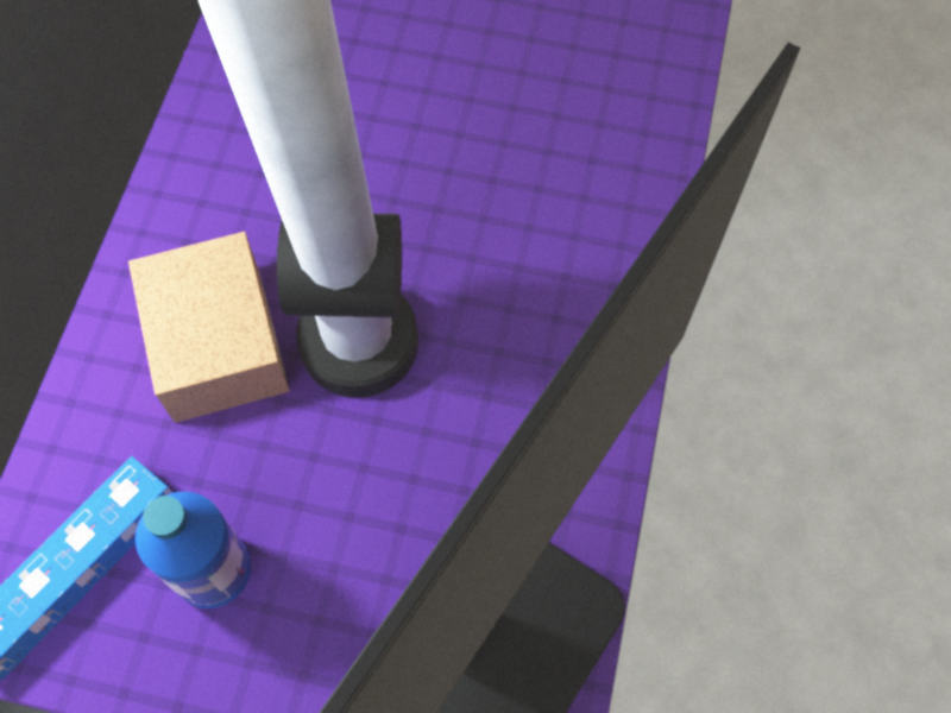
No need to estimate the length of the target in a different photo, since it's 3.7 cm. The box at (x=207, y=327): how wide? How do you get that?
Distance ≈ 98.8 cm
Edge pixels: (145, 343), (269, 312)
Size in the image = √((269 - 145)² + (343 - 312)²) = 128 px
Focal length ≈ 1100 px
Actual size = distance × size in the image / focal length = 98.8 × 128 / 1100 = 11.5 cm
